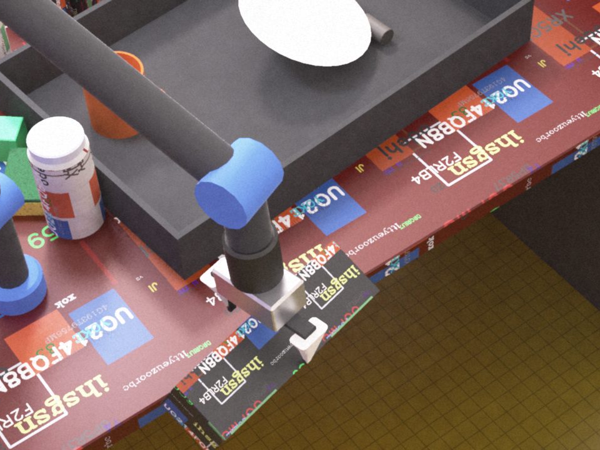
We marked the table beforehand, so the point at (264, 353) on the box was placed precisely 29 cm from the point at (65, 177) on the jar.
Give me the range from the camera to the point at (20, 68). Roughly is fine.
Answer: 133 cm
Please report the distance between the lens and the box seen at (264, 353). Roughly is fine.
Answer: 98 cm
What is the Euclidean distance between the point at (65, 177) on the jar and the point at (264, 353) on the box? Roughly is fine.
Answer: 29 cm
